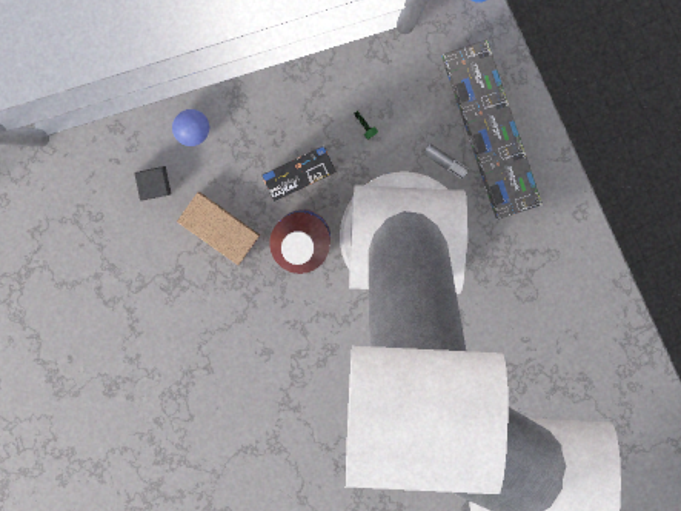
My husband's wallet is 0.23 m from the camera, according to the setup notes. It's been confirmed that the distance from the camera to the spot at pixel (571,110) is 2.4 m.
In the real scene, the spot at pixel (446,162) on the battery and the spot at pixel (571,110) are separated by 0.8 m, point to point.
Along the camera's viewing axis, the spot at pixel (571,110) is 2.4 m out.
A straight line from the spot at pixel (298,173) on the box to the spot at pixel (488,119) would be 0.2 m long.
